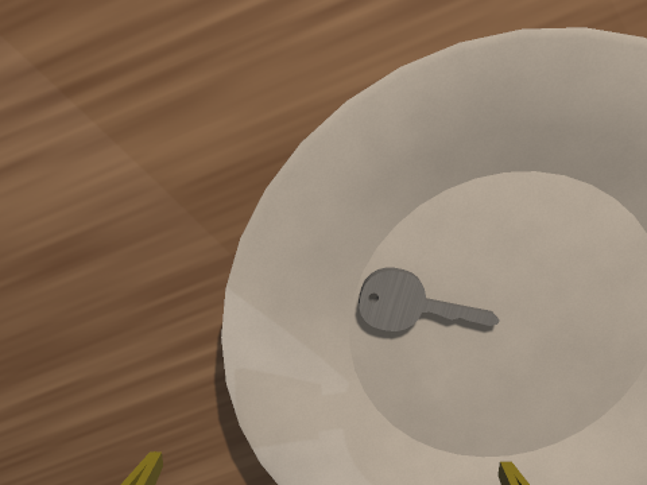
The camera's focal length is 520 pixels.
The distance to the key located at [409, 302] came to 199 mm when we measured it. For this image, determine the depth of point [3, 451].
227 mm.
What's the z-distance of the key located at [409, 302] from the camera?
199 mm.
